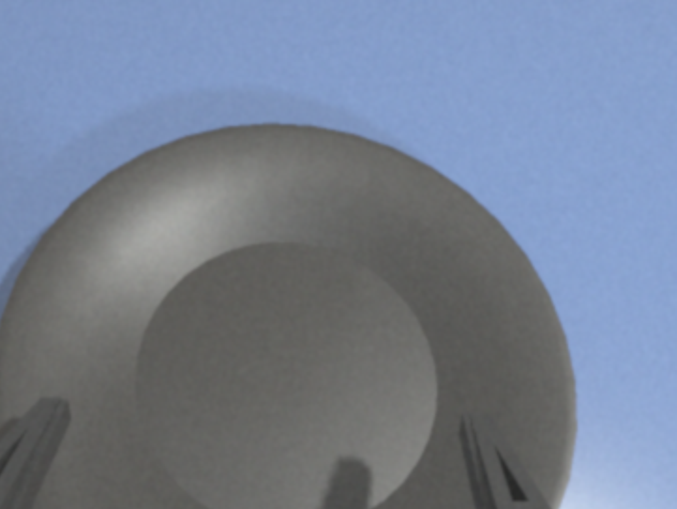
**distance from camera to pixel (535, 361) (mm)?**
191 mm.

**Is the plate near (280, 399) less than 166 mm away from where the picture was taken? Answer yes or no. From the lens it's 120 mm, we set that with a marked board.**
Yes.

